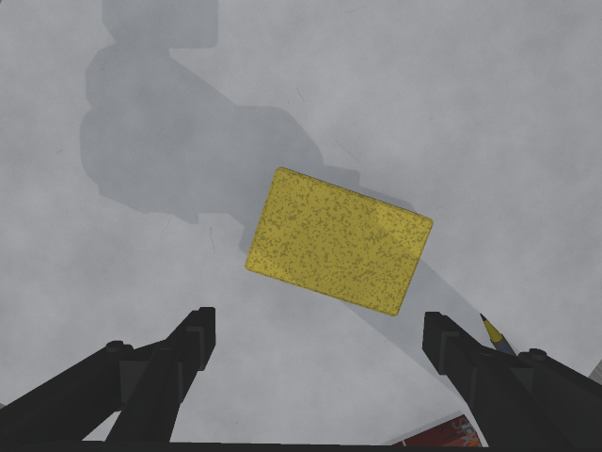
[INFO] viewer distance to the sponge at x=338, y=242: 23.9 cm
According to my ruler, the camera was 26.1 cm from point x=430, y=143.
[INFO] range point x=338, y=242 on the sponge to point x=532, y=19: 19 cm
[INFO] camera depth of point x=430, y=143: 26.1 cm
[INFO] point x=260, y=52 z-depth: 24.8 cm
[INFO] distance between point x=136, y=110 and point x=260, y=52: 8.7 cm
